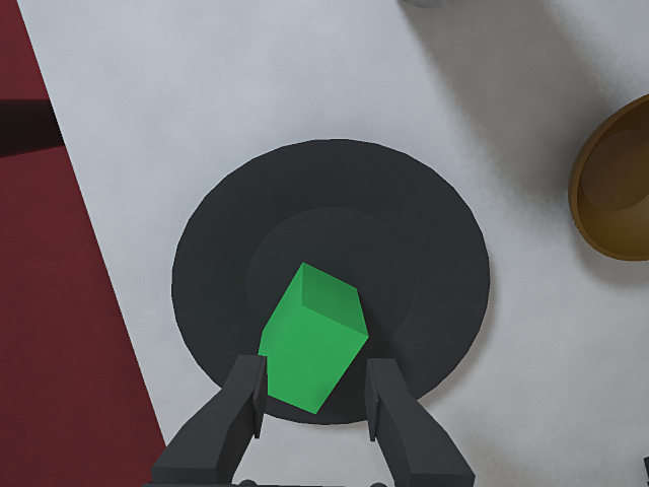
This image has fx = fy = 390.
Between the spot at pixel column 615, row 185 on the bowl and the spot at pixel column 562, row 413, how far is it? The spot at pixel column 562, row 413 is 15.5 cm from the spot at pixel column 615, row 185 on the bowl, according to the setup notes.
15.5 cm

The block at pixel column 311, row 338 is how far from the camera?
17.4 cm

